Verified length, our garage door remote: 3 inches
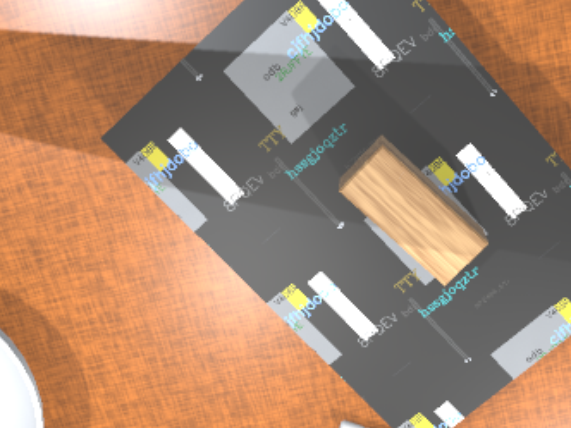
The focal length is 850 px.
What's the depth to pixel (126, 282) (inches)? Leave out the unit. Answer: 19.3
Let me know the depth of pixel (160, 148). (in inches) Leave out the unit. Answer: 16.9
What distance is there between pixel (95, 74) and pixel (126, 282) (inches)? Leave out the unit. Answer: 4.6
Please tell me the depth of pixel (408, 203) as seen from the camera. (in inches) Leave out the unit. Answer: 15.7
